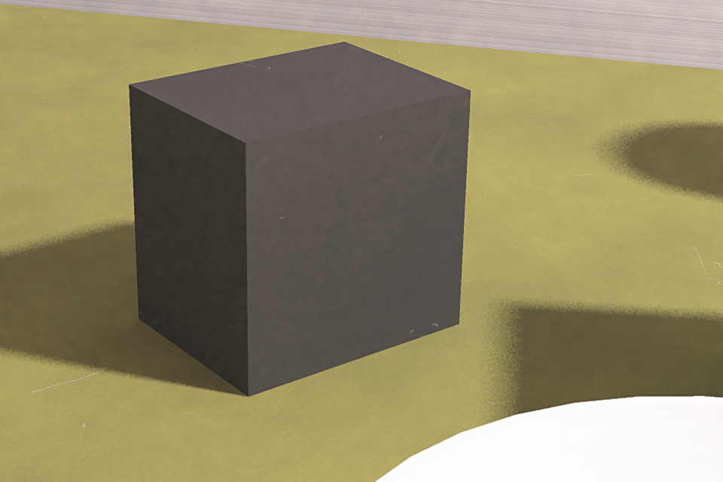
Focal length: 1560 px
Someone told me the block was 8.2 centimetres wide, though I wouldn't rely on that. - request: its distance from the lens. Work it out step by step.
Physical size ≈ 8.4 cm
Edges: (135, 225), (464, 212)
Size in pixels = √((464 - 135)² + (225 - 212)²) = 329 px
Depth = focal length × physical size / size in pixels = 1560 × 8.4 / 329 = 39.8 cm
